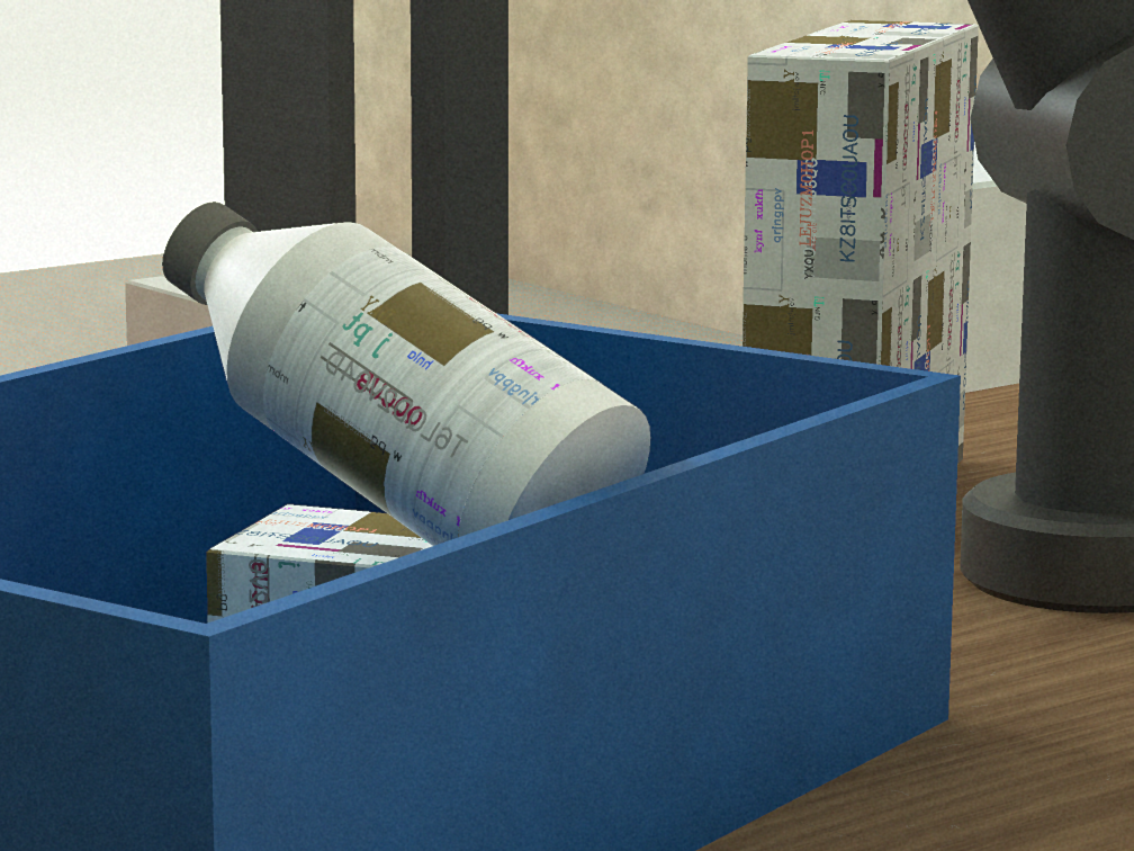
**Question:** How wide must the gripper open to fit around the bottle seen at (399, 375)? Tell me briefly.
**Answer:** In reality, the bottle seen at (399, 375) is 67 mm wide.

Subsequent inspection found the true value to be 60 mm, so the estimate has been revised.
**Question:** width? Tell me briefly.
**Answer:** Edge to edge, the bottle seen at (399, 375) spans 60 mm.

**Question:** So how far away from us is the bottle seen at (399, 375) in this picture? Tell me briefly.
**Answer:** Seen from the camera, the bottle seen at (399, 375) lies at a depth of 842 mm.

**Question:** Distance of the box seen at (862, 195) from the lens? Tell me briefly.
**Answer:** The depth of the box seen at (862, 195) is 1165 mm.

